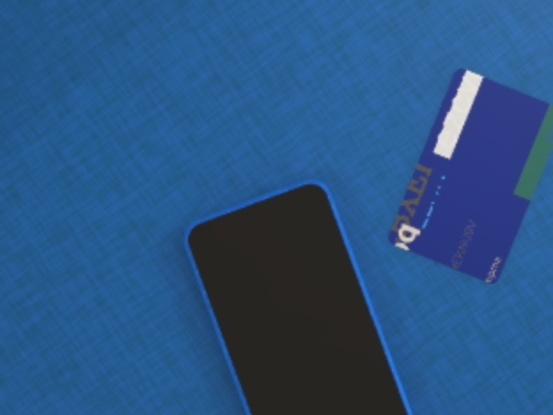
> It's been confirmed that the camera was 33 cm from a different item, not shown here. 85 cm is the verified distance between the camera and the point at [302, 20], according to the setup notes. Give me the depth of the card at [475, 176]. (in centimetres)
Depth: 84.9 cm.
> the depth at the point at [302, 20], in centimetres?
85 cm, going by the figure you gave.
